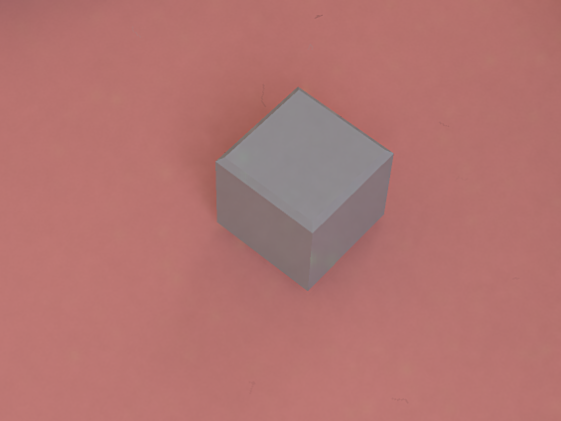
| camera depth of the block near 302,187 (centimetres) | 29.3 |
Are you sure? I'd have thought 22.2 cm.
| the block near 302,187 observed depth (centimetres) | 29.3 |
